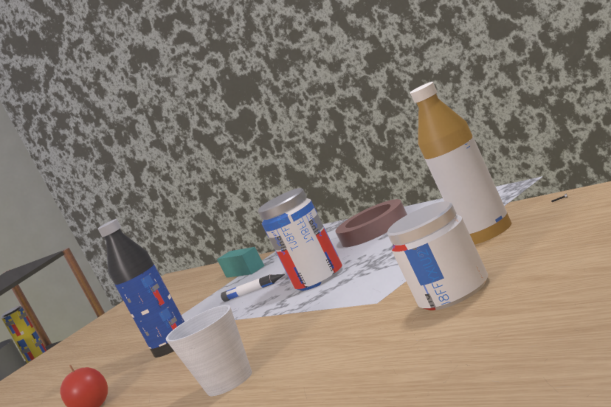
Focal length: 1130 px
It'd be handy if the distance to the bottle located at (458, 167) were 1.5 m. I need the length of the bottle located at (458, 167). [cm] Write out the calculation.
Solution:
Depth ≈ 136.7 cm
Edges: (421, 86), (490, 238)
Span in the image = √((490 − 421)² + (238 − 86)²) = 167 px
Physical span = depth × span in the image / focal length = 136.7 × 167 / 1130 = 20.2 cm
